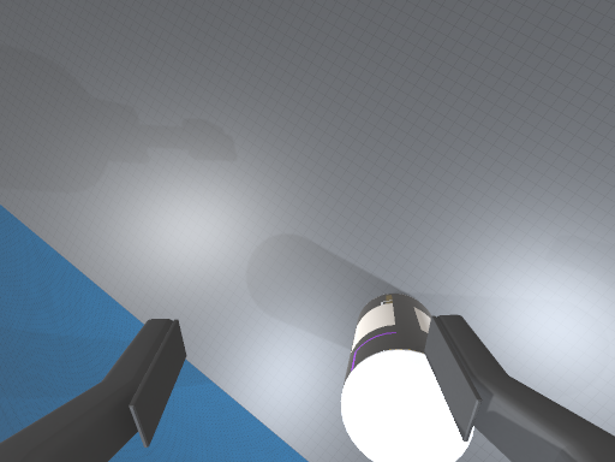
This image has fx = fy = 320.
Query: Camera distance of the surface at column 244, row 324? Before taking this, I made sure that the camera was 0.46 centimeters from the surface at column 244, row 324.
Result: About 31.2 centimeters, going by the photo. Is 0.46 centimeters a typo?
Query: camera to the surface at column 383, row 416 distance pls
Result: 16.3 centimeters.
